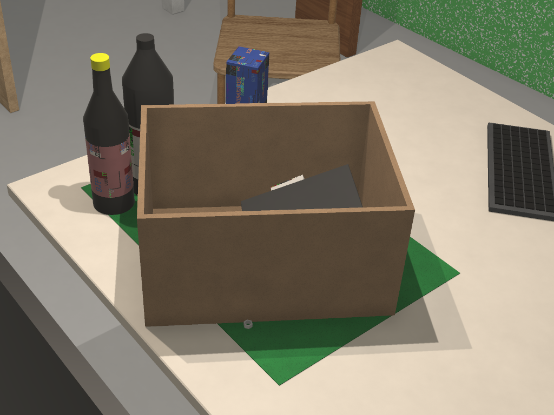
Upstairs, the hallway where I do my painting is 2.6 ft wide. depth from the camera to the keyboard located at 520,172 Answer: 5.4 ft.
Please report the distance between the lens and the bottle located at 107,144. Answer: 4.6 ft.
